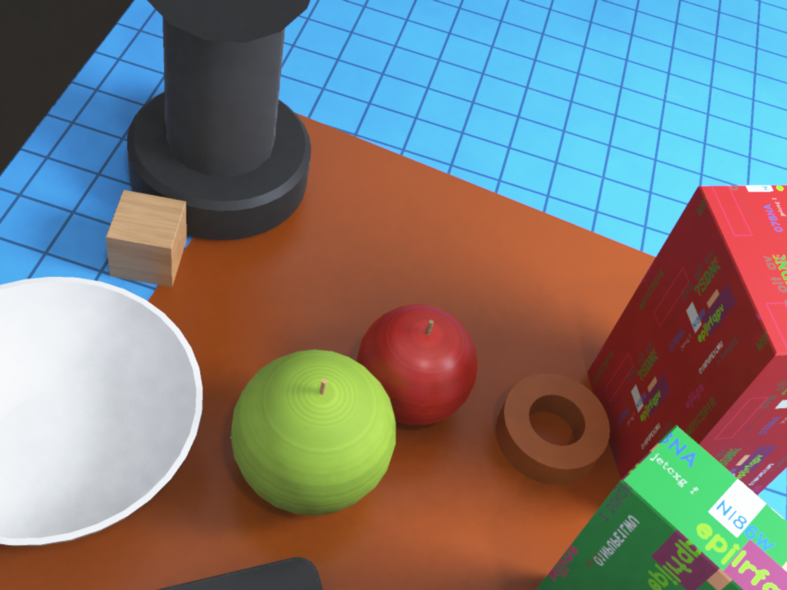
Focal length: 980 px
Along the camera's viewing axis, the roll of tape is 527 millimetres out.
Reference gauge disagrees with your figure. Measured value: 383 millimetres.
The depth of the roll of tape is 383 millimetres.
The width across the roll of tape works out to 43 millimetres.
